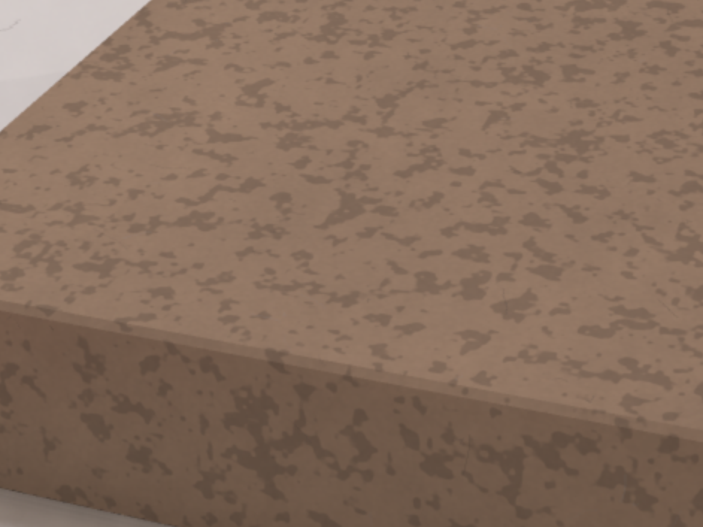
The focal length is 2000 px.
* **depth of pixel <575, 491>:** 7.8 inches
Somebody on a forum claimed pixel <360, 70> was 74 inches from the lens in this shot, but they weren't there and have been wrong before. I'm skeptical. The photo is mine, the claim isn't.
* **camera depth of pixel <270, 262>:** 8.7 inches
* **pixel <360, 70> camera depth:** 10.4 inches
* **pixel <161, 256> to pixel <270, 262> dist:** 0.5 inches
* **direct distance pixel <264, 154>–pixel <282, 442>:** 1.8 inches
